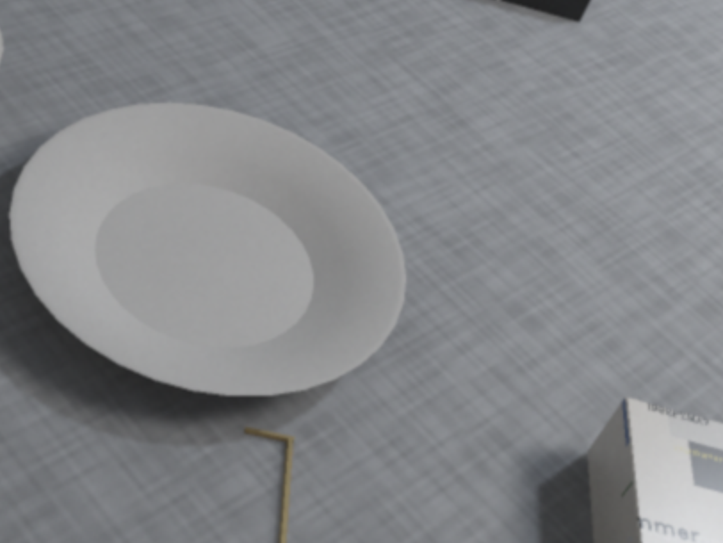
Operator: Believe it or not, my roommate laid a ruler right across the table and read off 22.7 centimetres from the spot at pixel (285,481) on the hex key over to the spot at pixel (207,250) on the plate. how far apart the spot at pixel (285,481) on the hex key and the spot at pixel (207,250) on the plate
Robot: 22.7 centimetres.
